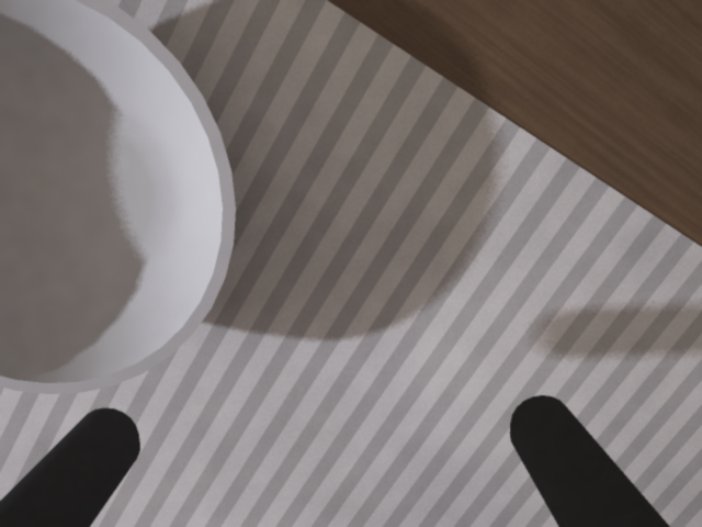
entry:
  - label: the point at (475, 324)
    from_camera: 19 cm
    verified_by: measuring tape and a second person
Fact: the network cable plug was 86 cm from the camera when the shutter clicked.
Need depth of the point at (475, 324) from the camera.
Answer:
19 cm
